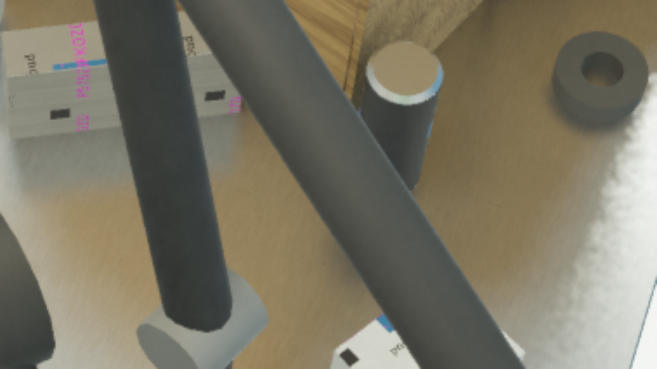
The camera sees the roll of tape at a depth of 184 cm.
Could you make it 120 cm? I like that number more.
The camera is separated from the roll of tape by 184 cm.
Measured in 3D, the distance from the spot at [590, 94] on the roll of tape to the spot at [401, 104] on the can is 21 cm.
